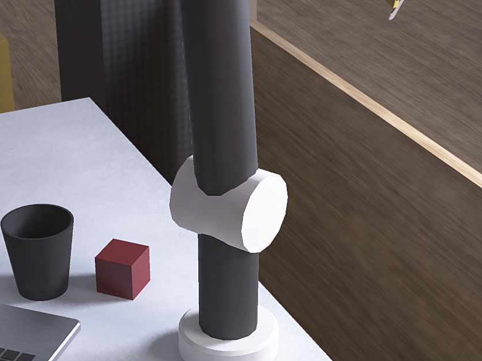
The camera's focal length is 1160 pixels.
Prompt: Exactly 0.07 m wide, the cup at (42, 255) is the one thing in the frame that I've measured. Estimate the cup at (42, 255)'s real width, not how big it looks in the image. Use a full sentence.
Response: For the cup at (42, 255), the width is 0.07 m.

